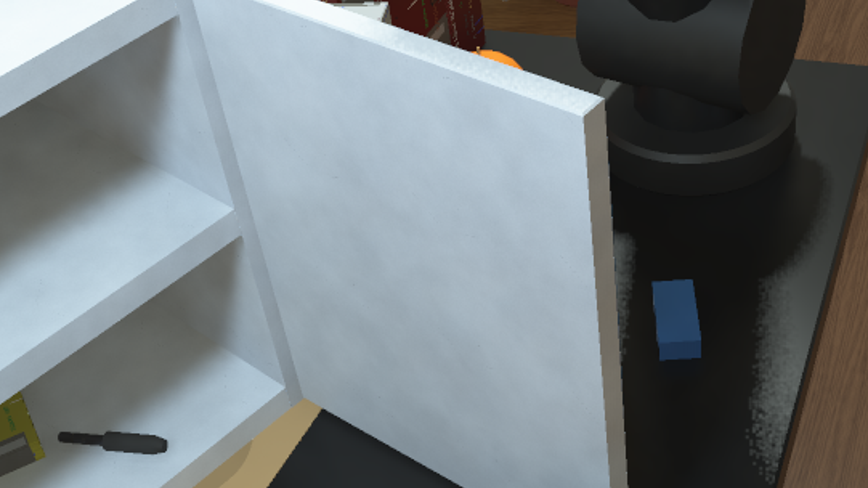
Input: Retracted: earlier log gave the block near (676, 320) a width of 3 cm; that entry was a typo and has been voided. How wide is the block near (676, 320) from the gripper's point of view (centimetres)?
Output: About 2.5 cm.
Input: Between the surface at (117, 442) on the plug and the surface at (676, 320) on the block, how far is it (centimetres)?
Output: That's roughly 33.3 cm.
